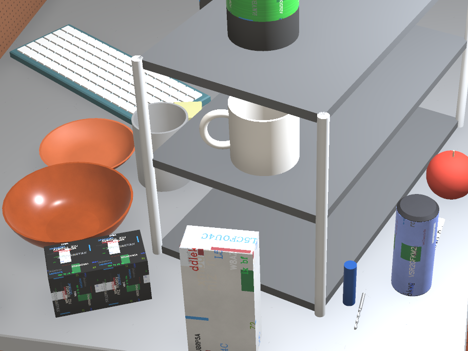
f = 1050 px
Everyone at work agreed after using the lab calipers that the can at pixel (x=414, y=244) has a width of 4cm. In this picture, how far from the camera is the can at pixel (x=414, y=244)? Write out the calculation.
Actual span ≈ 4.0 cm (as stated)
Edge pixels: (393, 243), (435, 246)
Apparent span = √((435 − 393)² + (246 − 243)²) = 42 px
Depth = focal length × actual span / apparent span = 1050 × 4.0 / 42 = 100.0 cm
